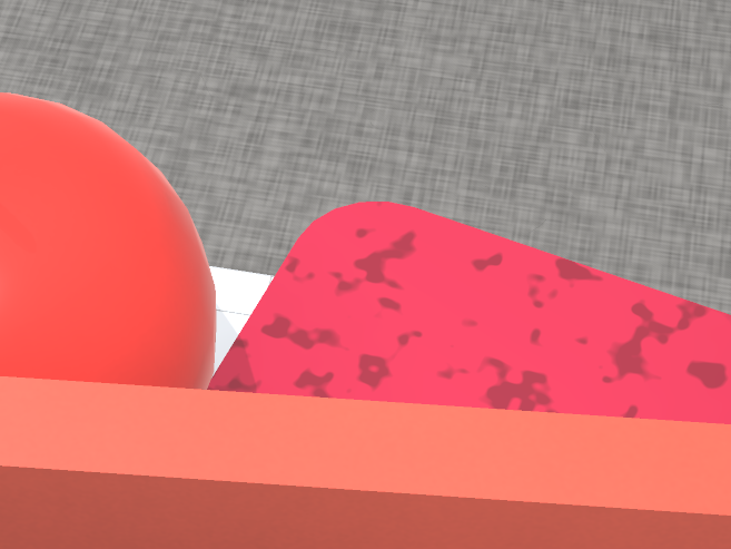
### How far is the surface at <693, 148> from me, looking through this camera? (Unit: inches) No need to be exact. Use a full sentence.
The range from the camera to the surface at <693, 148> is 62 inches.

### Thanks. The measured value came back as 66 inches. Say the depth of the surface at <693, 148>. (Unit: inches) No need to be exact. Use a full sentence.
The camera is separated from the surface at <693, 148> by 66 inches.

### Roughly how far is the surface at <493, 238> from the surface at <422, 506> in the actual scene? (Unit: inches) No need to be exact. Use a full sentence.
From the surface at <493, 238> to the surface at <422, 506> it is 5 inches.

